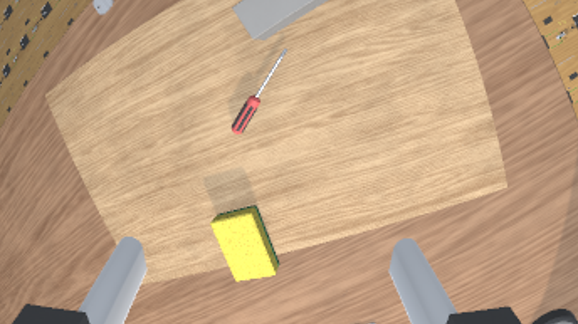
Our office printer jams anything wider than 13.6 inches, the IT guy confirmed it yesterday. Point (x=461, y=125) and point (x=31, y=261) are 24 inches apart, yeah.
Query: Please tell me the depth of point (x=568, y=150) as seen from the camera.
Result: 11.2 inches.
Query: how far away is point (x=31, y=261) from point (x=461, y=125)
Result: 24 inches.
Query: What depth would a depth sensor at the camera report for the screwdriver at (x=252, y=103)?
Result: 12.7 inches.
